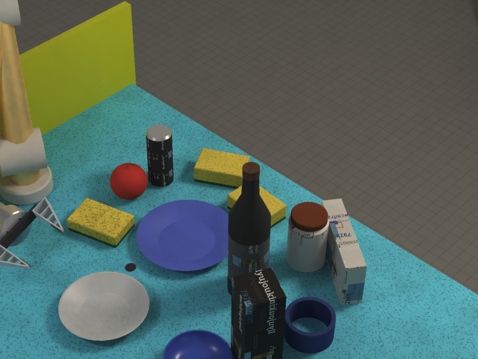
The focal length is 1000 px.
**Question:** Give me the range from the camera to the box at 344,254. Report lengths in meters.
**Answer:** Estimated at 1.82 m.

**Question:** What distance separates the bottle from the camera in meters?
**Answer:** It's 1.74 m away.

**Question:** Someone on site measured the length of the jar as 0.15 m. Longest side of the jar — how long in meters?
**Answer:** 0.15 m end to end.

